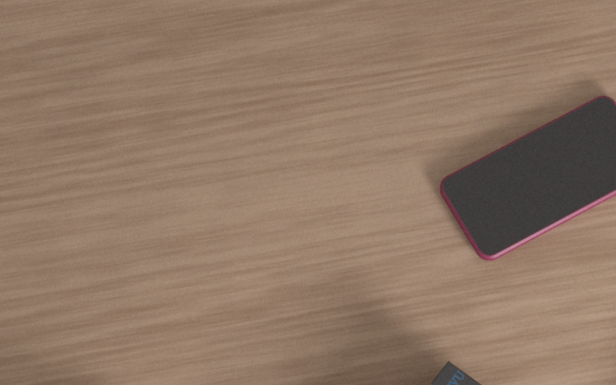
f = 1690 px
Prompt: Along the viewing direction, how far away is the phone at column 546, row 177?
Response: It's 118.7 centimetres away.

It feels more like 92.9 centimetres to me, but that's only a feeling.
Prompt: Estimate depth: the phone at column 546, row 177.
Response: I'd say 118.7 centimetres.

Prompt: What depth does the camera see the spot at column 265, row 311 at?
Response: Somewhere near 117.2 centimetres.

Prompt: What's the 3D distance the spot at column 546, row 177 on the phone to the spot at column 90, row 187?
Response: About 32.5 centimetres.

